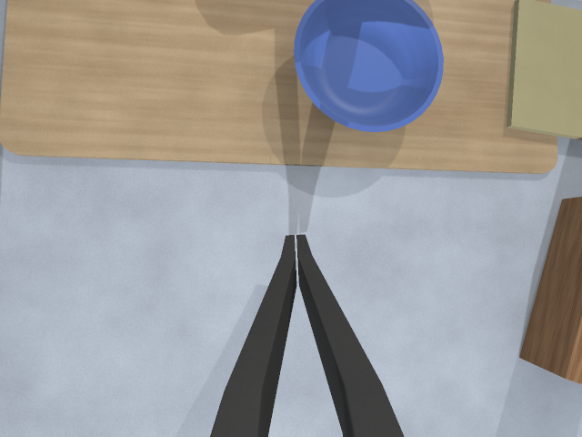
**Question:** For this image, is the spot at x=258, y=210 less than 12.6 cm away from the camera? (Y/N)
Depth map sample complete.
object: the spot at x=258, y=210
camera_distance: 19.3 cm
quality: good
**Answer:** N

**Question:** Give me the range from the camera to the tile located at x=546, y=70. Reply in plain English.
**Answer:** The tile located at x=546, y=70 sits 21.3 cm from the camera.

